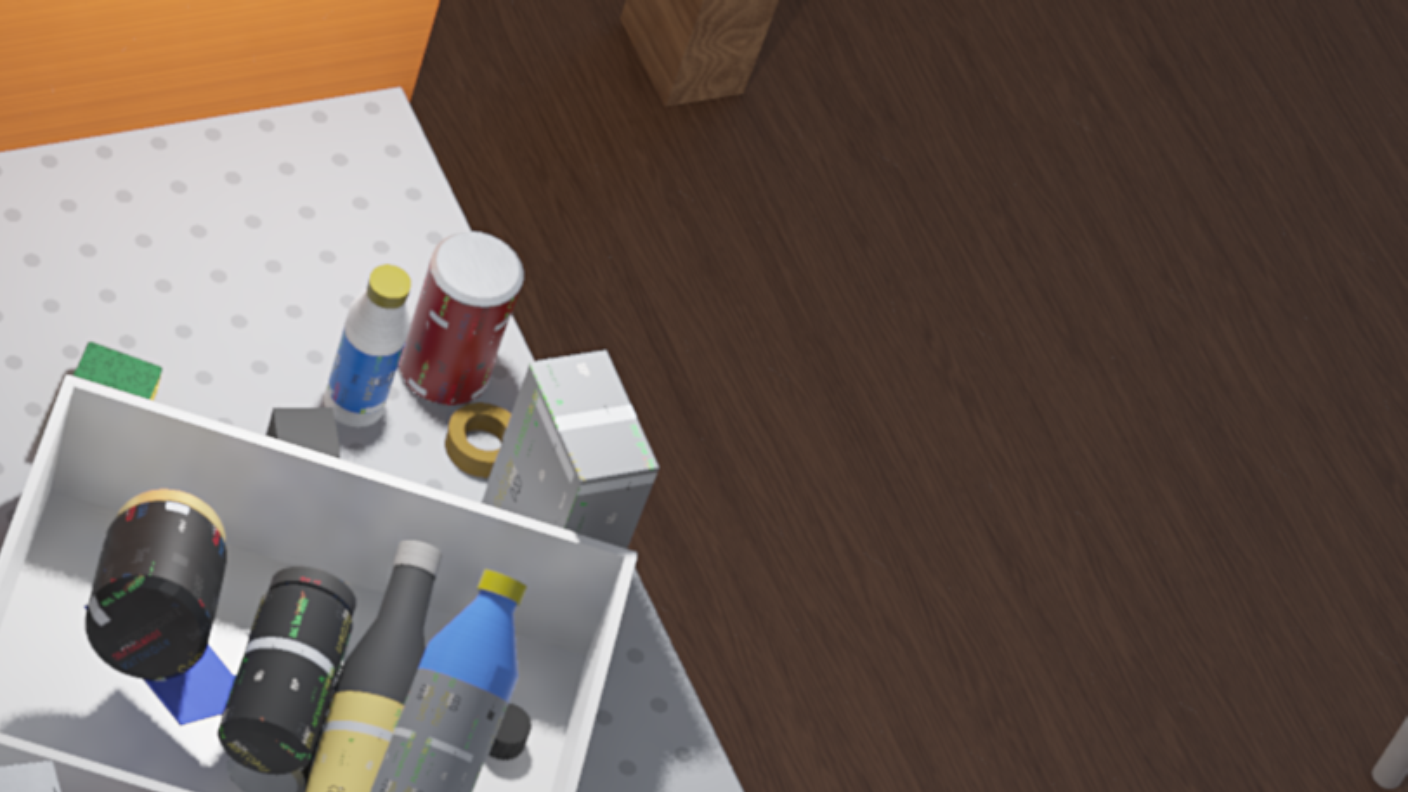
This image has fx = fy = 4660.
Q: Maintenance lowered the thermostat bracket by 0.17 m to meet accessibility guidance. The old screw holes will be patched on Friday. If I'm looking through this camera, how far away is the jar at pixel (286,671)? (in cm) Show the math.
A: True size ≈ 14.0 cm
Edge pixels: (254, 771), (321, 570)
Size in the image = √((321 - 254)² + (771 - 570)²) = 212 px
Depth = focal length · true size / size in the image = 4660 · 14.0 / 212 = 307.7 cm
